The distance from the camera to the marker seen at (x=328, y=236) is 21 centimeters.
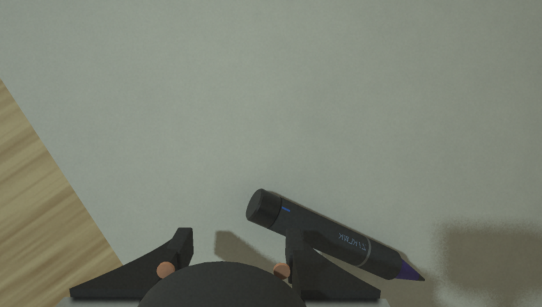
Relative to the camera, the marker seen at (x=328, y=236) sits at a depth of 21 centimeters.
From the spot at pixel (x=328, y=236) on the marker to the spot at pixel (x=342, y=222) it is 3.1 centimeters.
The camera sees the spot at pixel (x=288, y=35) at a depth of 20.9 centimeters.
